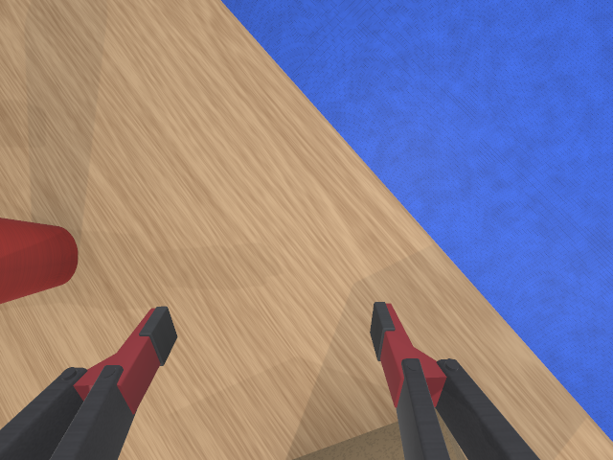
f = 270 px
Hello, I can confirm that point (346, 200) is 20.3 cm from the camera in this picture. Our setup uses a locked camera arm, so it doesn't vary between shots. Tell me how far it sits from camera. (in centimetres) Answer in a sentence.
The range from the camera to point (346, 200) is 20.3 centimetres.
